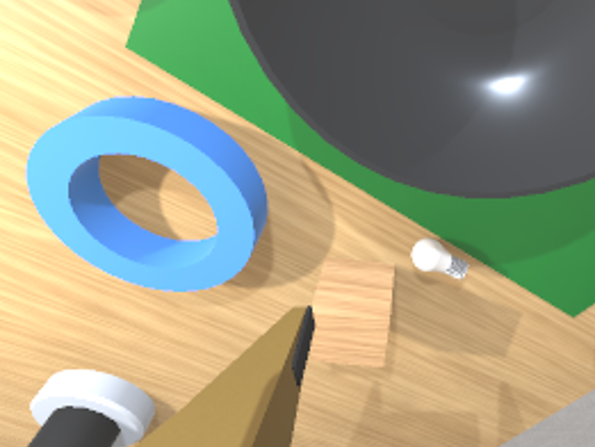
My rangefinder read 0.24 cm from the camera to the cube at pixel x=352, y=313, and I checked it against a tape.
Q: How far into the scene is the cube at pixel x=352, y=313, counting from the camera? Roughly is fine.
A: It looks closer to 0.24 meters, so I'd double-check that 0.24 cm.
